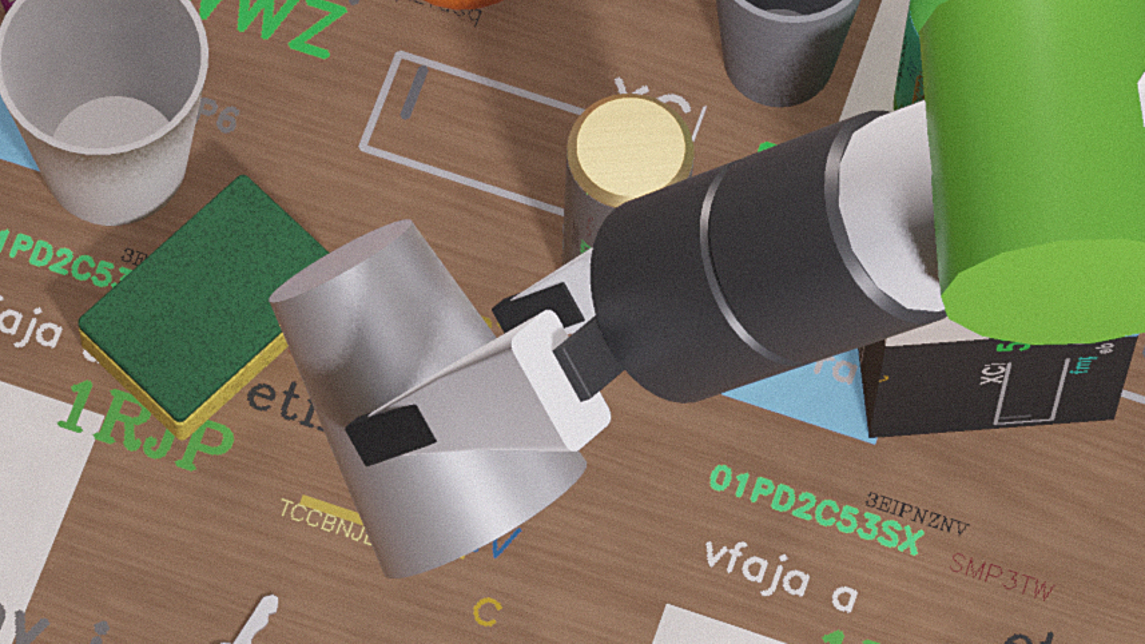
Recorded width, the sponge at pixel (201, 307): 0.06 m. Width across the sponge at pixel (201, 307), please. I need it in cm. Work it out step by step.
Physical size ~ 6.0 cm (from the question)
So the width is 6.0 cm.
